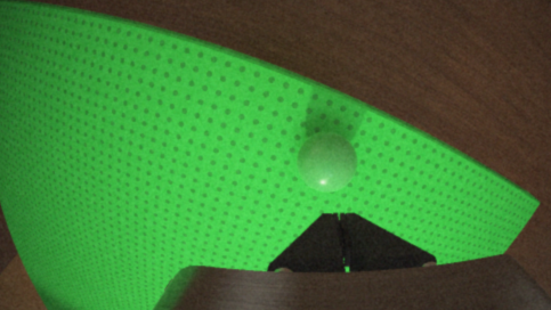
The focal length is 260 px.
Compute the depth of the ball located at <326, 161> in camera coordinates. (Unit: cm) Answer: 16
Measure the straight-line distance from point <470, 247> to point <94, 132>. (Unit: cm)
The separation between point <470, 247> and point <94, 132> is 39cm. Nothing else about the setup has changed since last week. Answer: 39
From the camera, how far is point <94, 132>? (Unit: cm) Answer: 19.1
